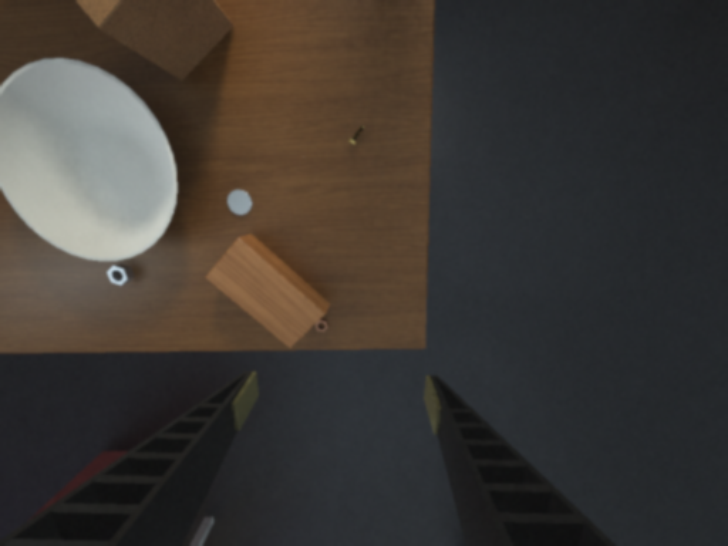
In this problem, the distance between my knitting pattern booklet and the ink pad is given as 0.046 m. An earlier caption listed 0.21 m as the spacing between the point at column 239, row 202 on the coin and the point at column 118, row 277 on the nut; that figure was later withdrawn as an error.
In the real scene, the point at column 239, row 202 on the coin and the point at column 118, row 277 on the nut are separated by 0.166 m, point to point.
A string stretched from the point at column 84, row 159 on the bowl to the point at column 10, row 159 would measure 0.051 m.
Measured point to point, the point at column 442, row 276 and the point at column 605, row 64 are 0.893 m apart.
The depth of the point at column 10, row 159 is 0.25 m.
